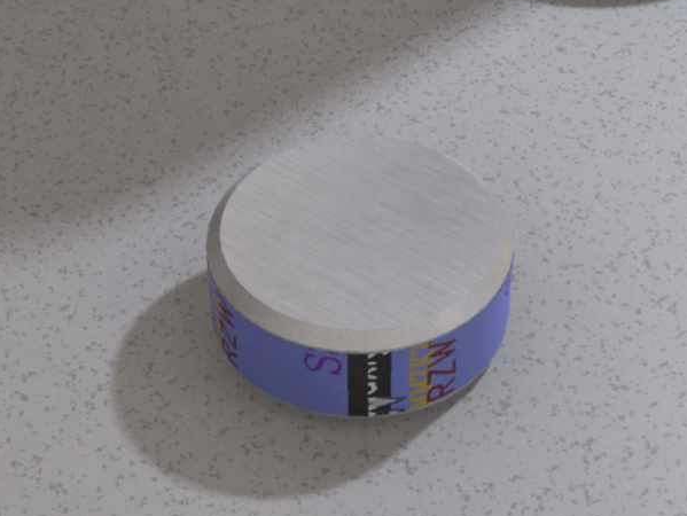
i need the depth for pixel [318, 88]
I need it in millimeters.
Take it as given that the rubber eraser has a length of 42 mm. 616
